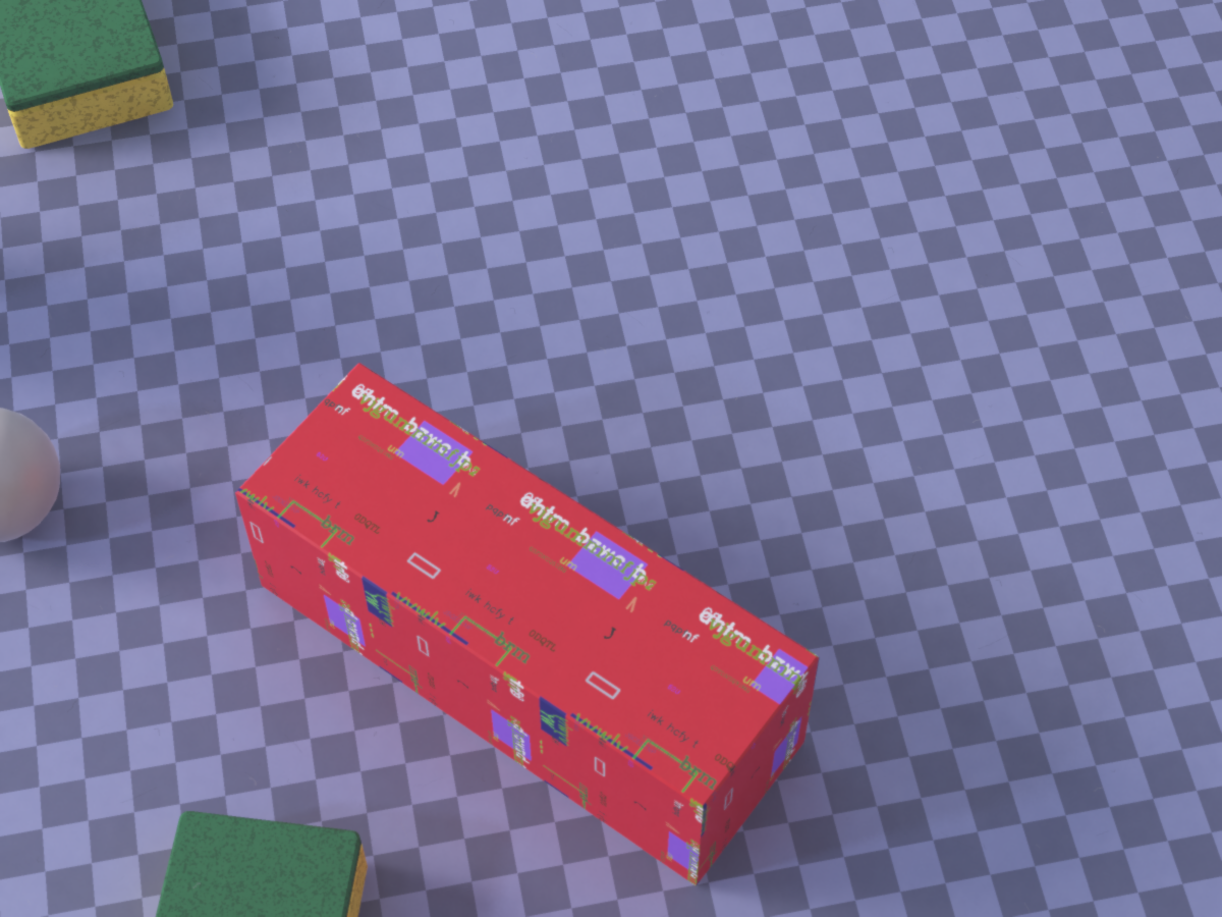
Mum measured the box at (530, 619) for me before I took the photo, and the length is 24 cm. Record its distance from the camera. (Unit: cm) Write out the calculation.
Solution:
True span = 24.0 cm (from the question)
Edge pixels: (283, 443), (773, 782)
Span in the image = √((773 - 283)² + (782 - 443)²) = 596 px
Focal length ≈ 2230 px
Distance from the camera = focal length · true span / span in the image = 2230 · 24.0 / 596 = 89.8 cm
